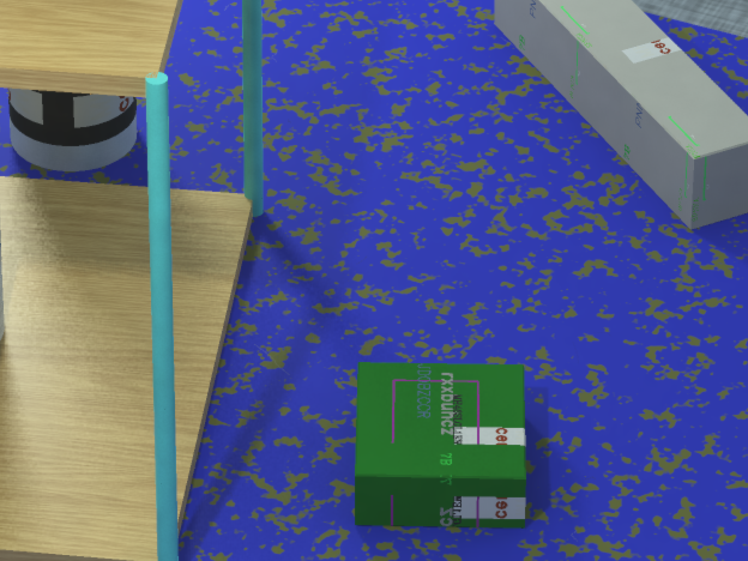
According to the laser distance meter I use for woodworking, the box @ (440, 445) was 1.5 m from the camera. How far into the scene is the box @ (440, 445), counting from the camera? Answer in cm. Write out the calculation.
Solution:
Distance = 150.0 cm (as stated)
There's nothing to calculate: the depth is 150.0 cm.
